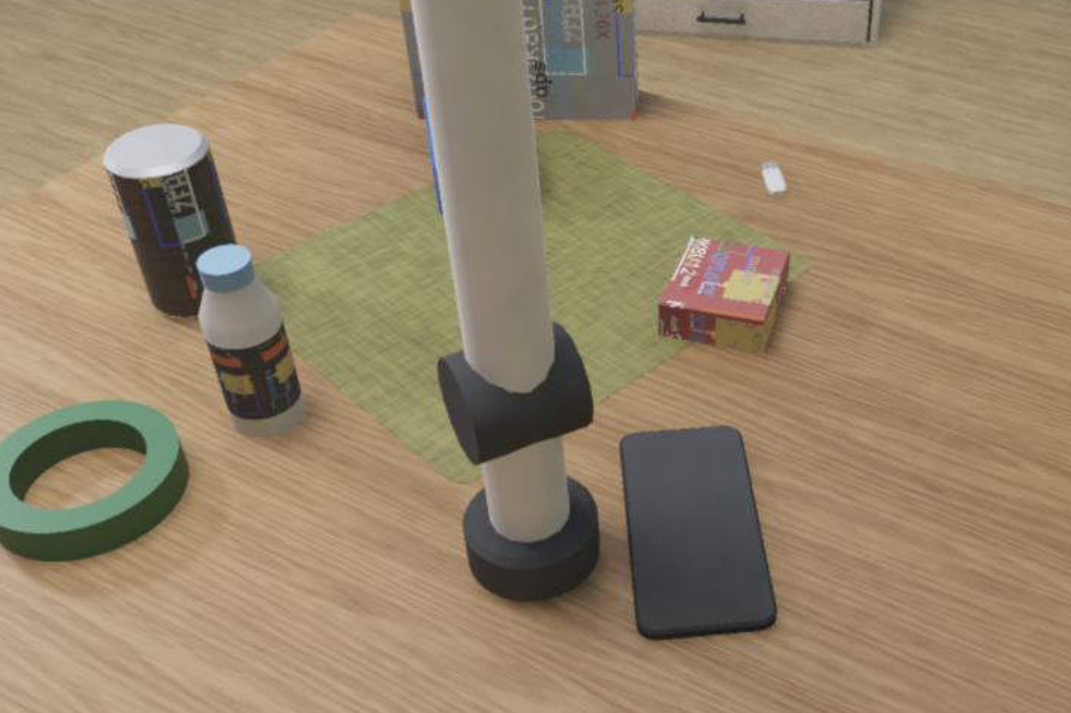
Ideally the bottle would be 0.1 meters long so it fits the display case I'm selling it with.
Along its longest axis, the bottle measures 0.13 meters.
